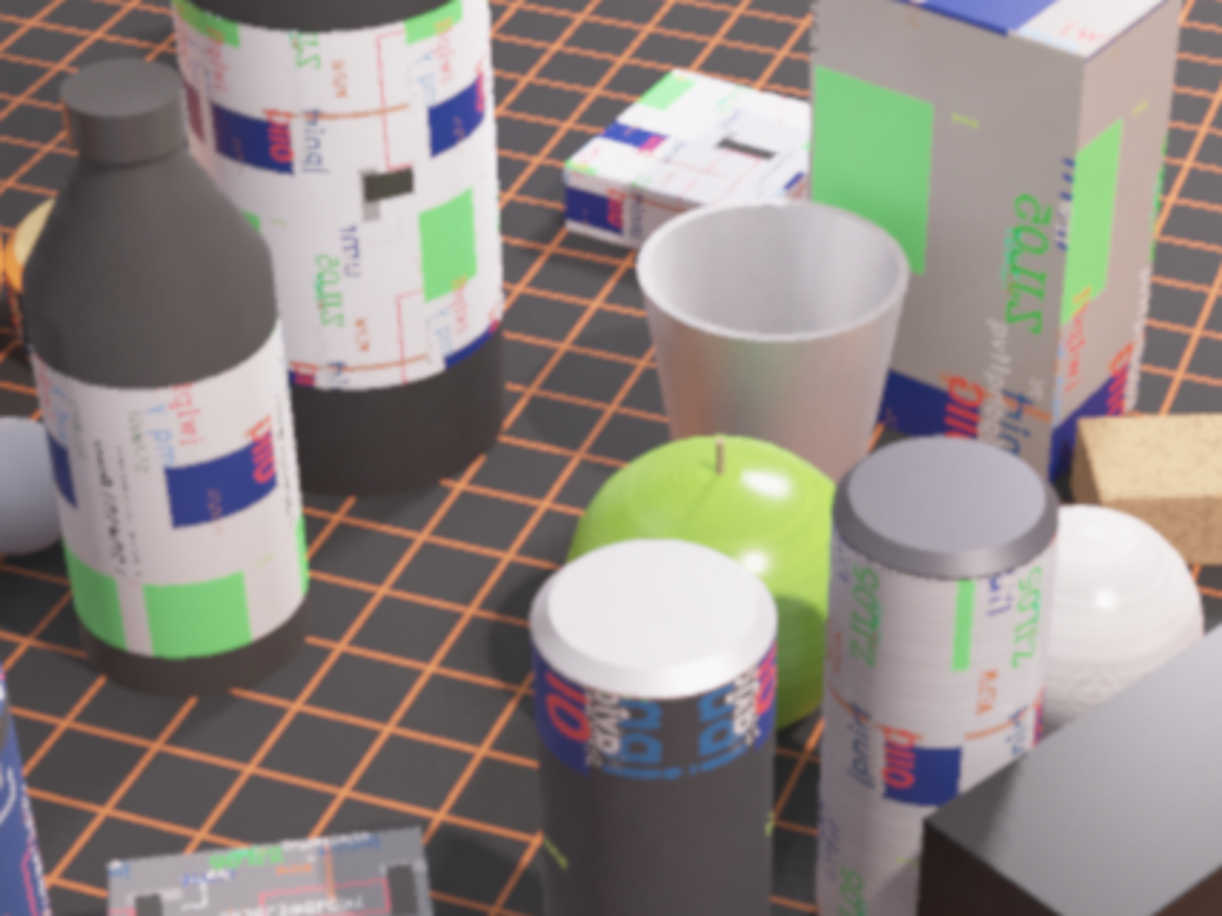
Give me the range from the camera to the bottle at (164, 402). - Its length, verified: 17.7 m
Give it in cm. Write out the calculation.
17.7 m can't be right, so I'll go by the picture.
Physical size: about 17.7 cm
Edges: (111, 60), (216, 692)
Size in pixels = sqrt((216 - 111)^2 + (692 - 60)^2) = 641 px
Focal length: about 2840 px
Distance = focal length * physical size / size in pixels = 2840 * 17.7 / 641 = 78.4 cm
